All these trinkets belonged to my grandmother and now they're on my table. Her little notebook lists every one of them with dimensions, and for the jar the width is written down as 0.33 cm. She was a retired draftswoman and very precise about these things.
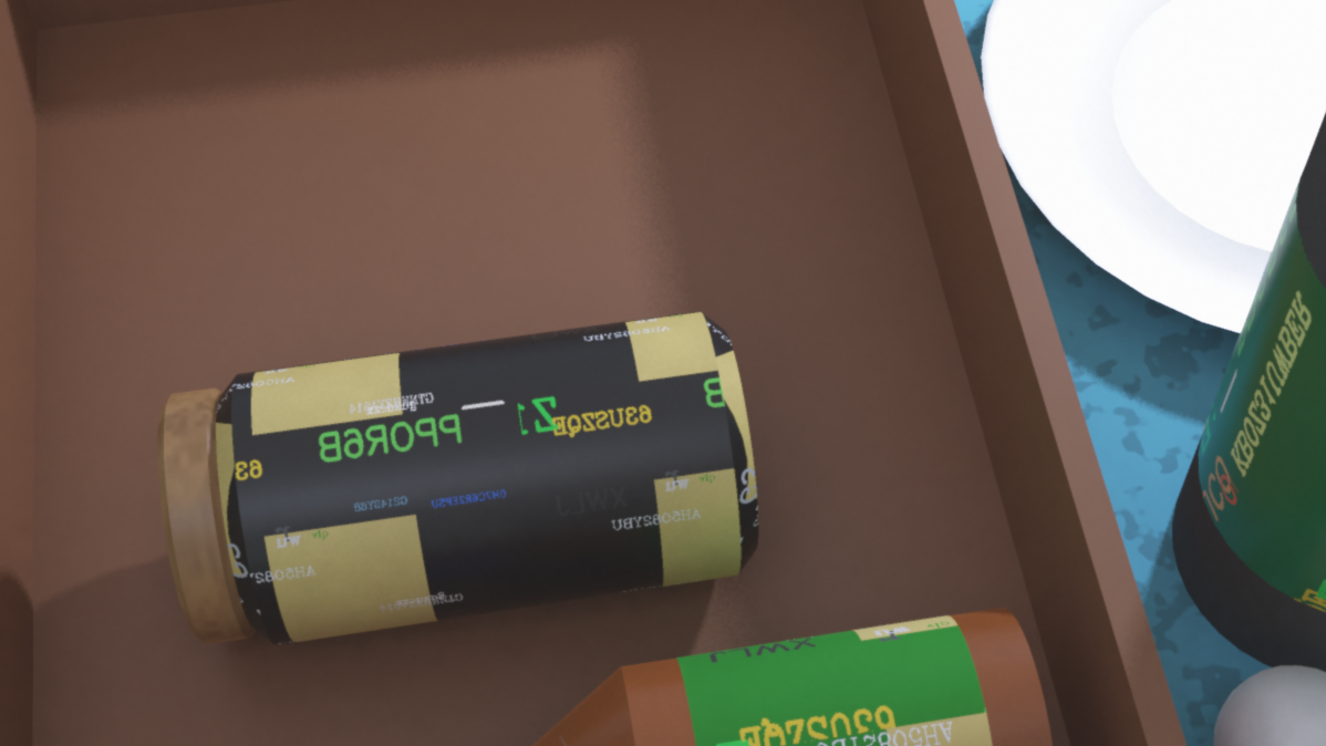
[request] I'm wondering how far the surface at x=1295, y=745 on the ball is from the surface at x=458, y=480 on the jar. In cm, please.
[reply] 23 cm.
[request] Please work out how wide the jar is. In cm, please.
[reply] I think there's been a mix-up: it looks like 7 cm, not 0.33 cm.
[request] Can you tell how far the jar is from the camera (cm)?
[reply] 54 cm.
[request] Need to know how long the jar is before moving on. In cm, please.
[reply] 15 cm.
